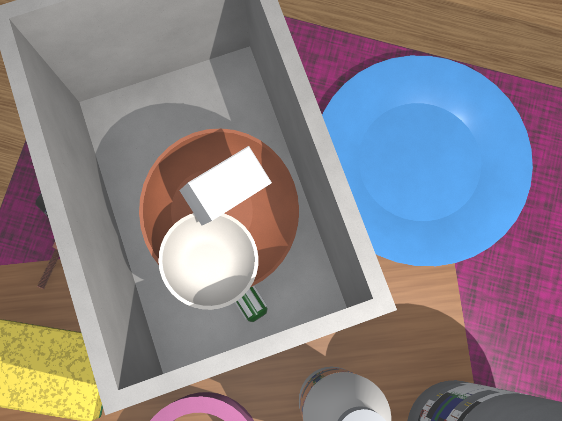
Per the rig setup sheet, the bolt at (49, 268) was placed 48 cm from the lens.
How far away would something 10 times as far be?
480 cm

